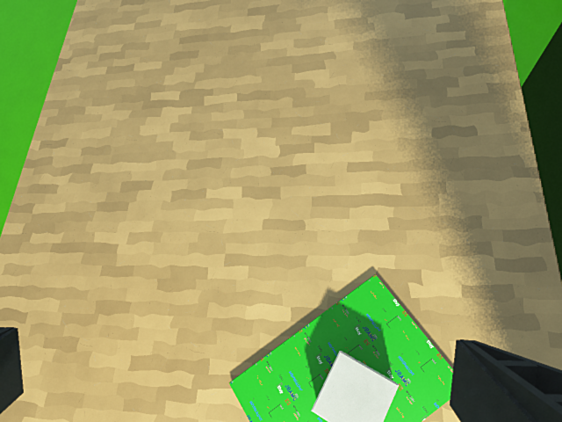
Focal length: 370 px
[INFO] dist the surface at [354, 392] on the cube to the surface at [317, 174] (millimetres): 276
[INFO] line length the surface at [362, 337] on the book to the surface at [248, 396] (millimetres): 143
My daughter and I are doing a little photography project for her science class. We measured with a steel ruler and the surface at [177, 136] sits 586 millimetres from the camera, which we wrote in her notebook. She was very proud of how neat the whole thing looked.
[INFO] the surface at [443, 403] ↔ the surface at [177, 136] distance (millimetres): 500
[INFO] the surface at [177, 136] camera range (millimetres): 586
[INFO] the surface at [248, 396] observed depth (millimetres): 422
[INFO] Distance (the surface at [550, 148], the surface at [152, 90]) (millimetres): 967
